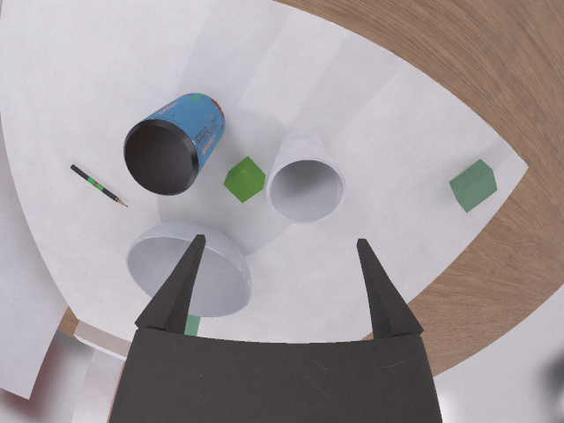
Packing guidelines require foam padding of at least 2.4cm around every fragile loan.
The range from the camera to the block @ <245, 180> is 29cm.
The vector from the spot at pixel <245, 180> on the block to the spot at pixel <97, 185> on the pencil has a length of 26cm.
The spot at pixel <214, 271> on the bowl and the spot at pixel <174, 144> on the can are 30cm apart.
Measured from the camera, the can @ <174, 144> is 18cm away.
